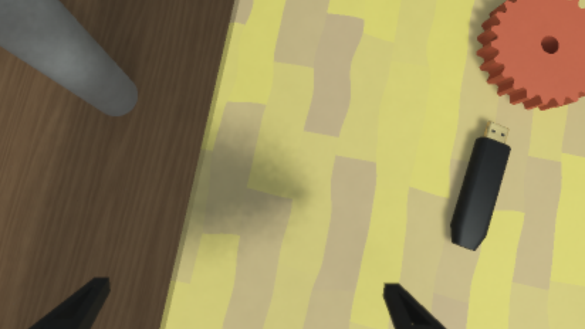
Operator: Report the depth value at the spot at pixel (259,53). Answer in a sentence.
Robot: The camera is separated from the spot at pixel (259,53) by 6.1 inches.
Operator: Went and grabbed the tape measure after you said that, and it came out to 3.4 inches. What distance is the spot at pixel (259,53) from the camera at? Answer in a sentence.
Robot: The spot at pixel (259,53) is at a depth of 3.4 inches.
